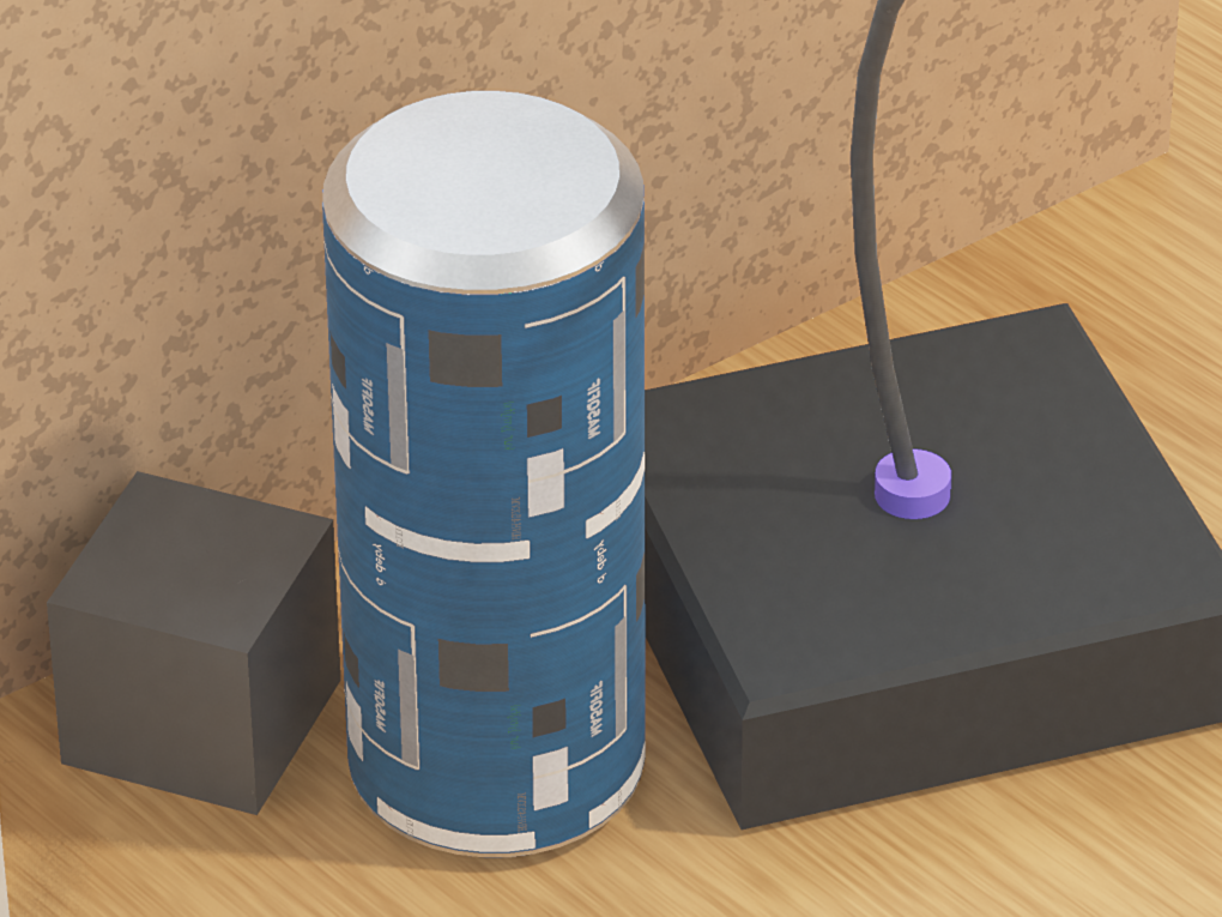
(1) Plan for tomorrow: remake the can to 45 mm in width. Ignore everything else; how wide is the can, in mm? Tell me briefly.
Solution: Looks like 52 mm.
